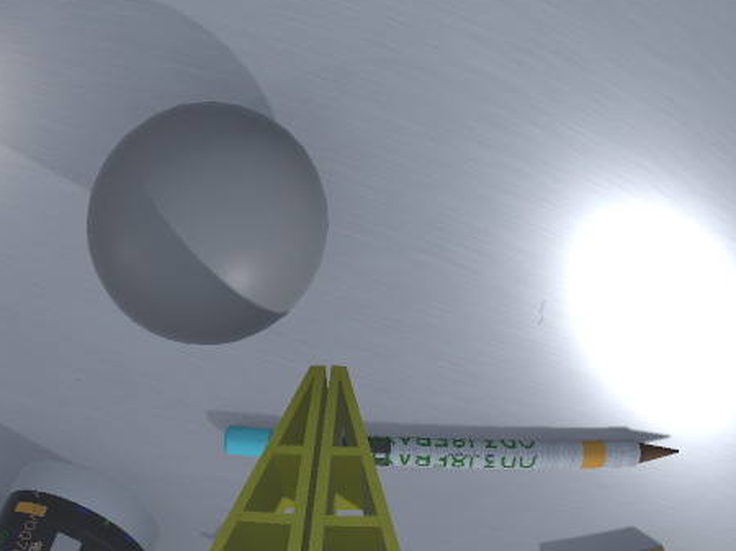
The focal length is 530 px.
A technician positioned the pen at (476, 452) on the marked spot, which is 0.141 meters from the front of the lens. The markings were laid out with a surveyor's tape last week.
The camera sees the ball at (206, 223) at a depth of 0.07 meters.
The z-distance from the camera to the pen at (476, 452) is 0.141 meters.
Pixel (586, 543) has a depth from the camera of 0.18 meters.
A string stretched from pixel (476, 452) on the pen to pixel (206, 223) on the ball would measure 0.105 meters.
